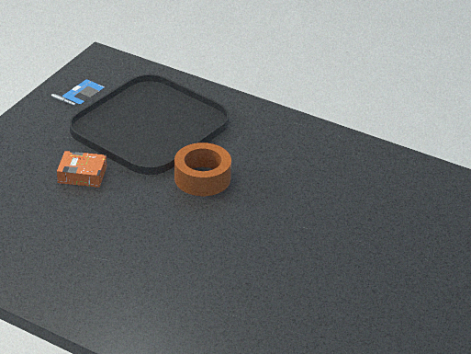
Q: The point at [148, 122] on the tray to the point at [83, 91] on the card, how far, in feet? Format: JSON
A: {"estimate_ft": 0.6}
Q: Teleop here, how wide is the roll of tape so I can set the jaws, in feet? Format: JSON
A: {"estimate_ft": 0.4}
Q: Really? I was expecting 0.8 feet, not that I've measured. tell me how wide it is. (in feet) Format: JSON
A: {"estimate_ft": 0.4}
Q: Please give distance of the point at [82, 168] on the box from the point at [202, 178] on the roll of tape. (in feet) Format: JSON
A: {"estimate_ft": 0.8}
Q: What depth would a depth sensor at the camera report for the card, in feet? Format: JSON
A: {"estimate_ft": 8.9}
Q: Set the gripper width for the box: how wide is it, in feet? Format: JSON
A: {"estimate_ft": 0.3}
